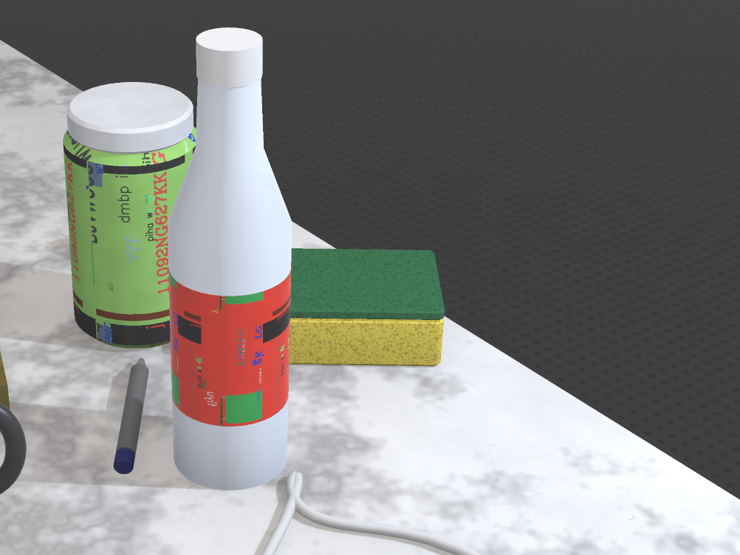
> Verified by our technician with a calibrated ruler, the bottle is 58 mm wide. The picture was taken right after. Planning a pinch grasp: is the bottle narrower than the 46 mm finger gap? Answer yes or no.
no
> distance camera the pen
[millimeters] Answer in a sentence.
That's 793 mm.
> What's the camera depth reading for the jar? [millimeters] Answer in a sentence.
The camera is 818 mm from the jar.
